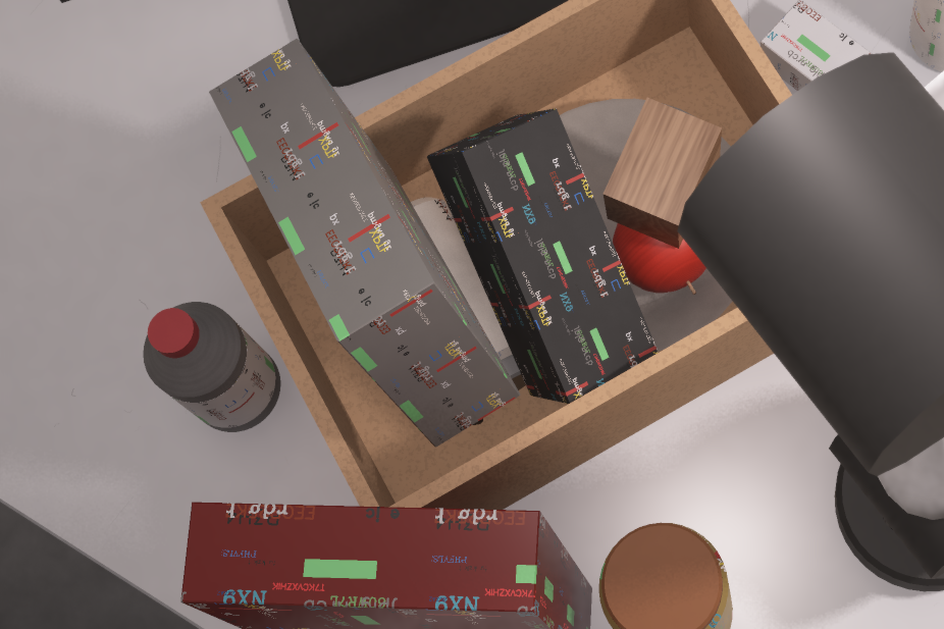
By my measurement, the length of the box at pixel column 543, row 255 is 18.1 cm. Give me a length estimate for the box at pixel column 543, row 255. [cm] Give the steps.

Physical size ≈ 18.1 cm (your figure)
Answer: 18.1 cm
